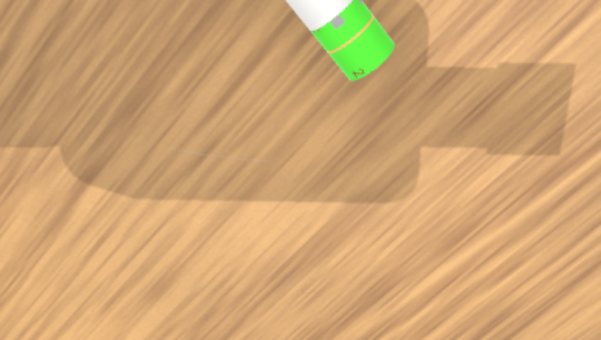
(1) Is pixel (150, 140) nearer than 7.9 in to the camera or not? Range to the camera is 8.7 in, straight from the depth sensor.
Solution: no
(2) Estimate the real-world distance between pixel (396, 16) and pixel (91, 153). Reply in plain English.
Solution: Between pixel (396, 16) and pixel (91, 153), the distance is 4.2 in.
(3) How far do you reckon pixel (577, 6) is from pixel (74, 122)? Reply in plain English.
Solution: The vector from pixel (577, 6) to pixel (74, 122) has a length of 6.1 in.
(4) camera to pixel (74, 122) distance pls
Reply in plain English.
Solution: The z-distance from the camera to pixel (74, 122) is 8.7 in.
